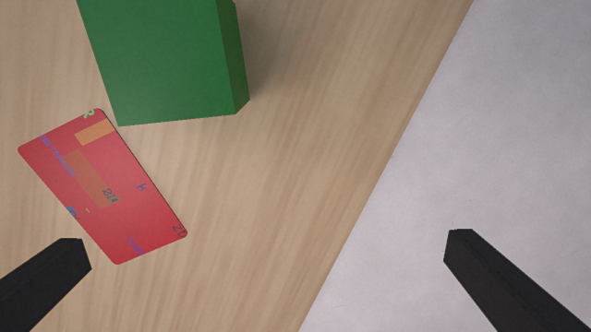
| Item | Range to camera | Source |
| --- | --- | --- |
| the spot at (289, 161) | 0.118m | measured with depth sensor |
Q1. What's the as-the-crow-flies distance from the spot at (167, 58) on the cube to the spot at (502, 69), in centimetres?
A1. approx. 12.3 cm

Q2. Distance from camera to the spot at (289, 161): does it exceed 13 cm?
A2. nope

